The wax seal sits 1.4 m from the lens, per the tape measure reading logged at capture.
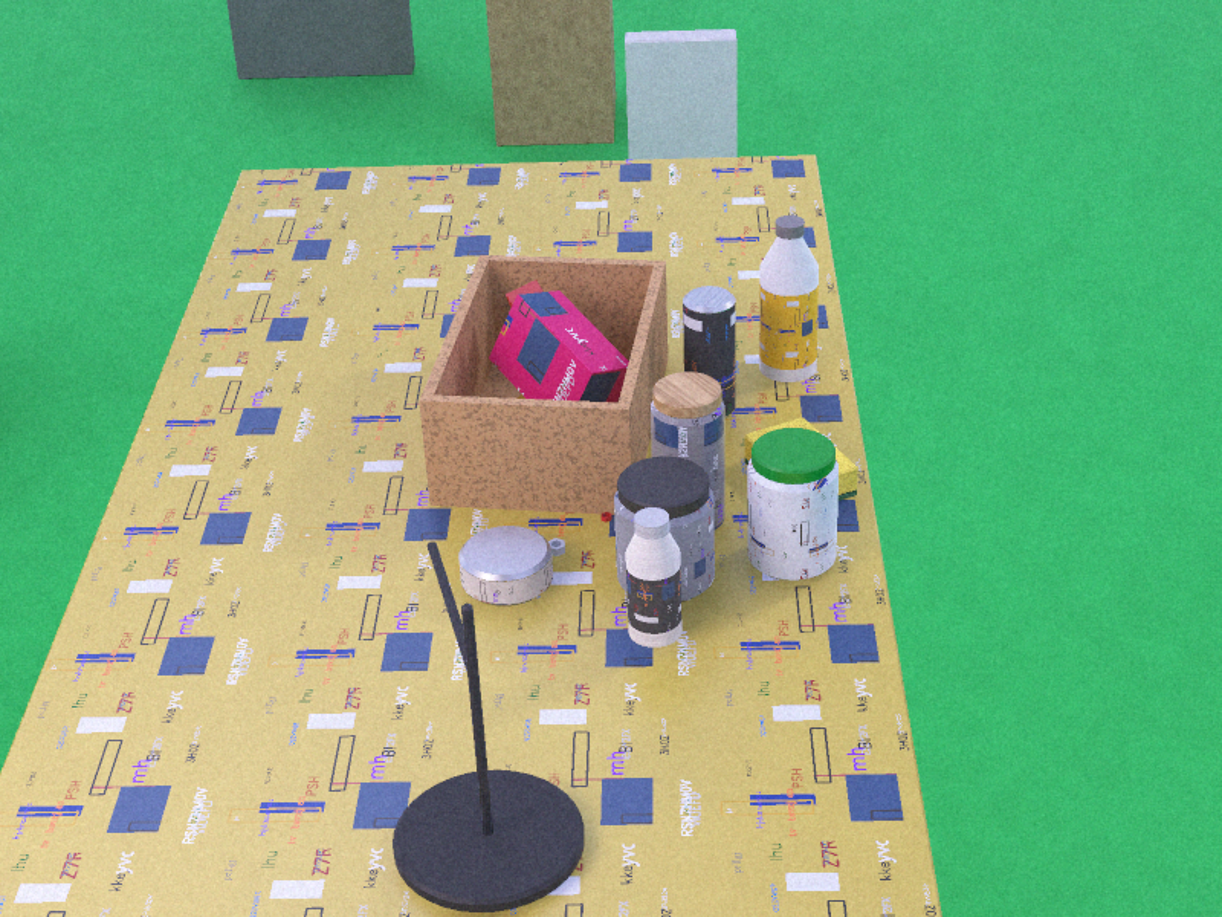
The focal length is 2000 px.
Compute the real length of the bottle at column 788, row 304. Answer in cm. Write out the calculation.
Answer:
Depth ≈ 209.1 cm
Edge pixels: (788, 216), (788, 381)
Apparent size = 381 − 216 = 165 px
Physical size = depth × apparent size / focal length = 209.1 × 165 / 2000 = 17.3 cm
